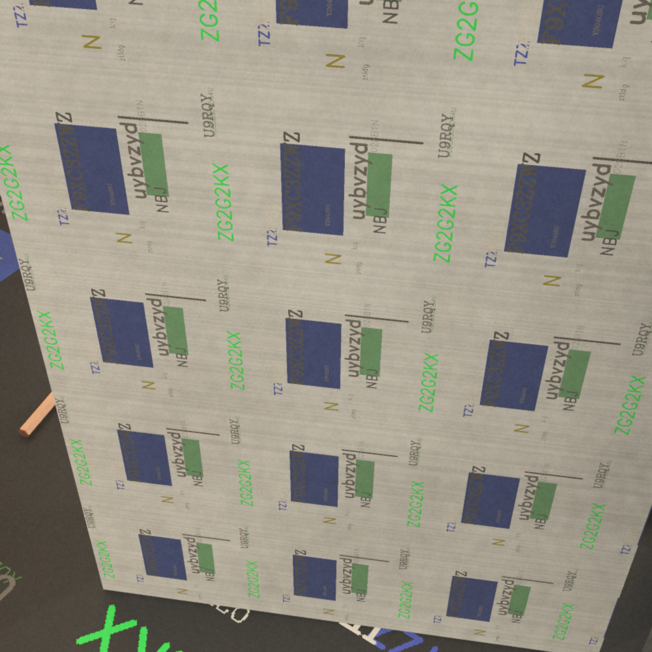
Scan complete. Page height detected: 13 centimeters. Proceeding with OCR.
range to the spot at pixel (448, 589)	38 centimeters.
